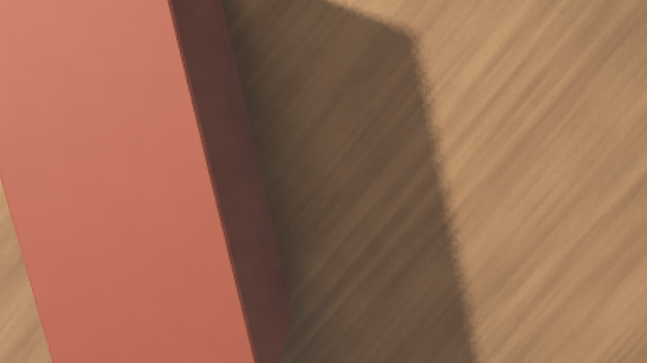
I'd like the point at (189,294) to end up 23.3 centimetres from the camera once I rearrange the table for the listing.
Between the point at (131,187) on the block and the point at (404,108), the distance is 8.9 centimetres.
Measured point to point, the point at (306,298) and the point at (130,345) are 7.5 centimetres apart.
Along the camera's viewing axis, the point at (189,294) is 22.1 centimetres out.
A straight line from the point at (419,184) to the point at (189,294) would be 8.5 centimetres long.
